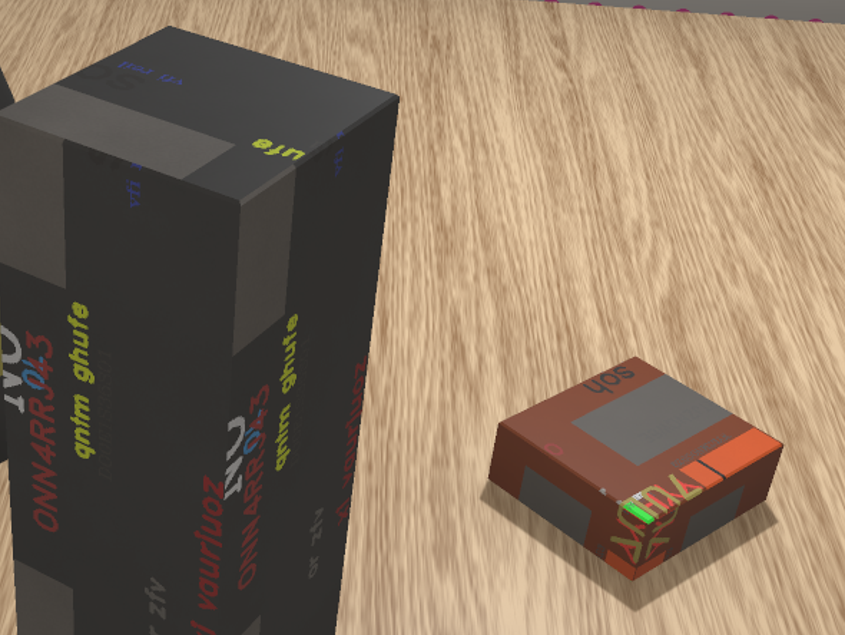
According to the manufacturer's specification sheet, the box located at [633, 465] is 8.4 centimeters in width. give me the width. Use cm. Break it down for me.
Physical size ~ 8.4 cm (your figure)
So the width is 8.4 cm.
